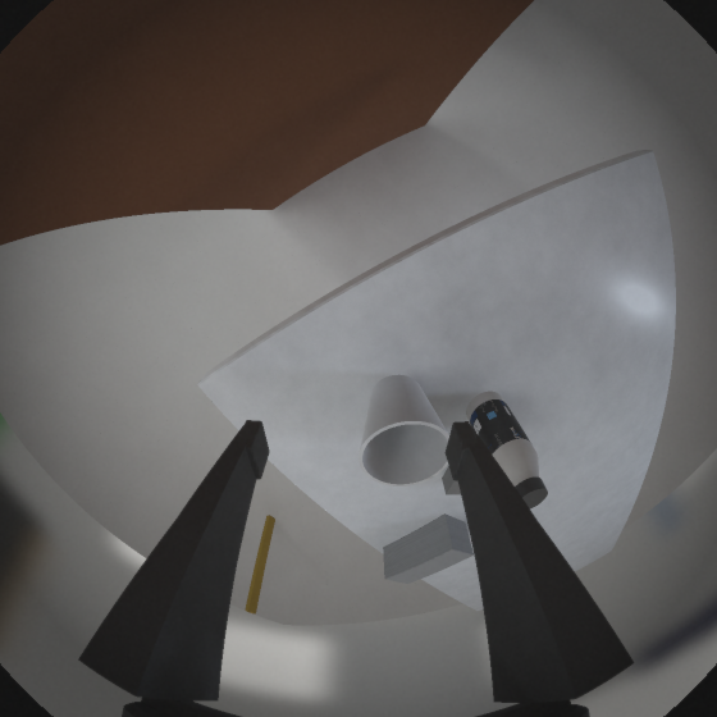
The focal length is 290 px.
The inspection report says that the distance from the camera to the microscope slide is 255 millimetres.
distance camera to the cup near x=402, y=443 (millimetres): 272
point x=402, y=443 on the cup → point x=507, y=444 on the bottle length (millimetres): 99
